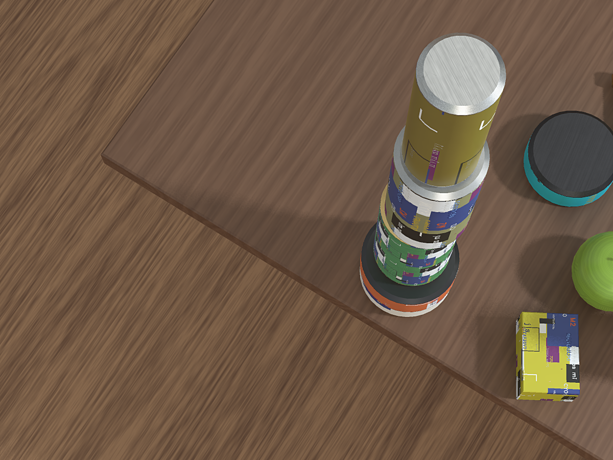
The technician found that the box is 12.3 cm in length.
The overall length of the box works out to 12.3 cm.
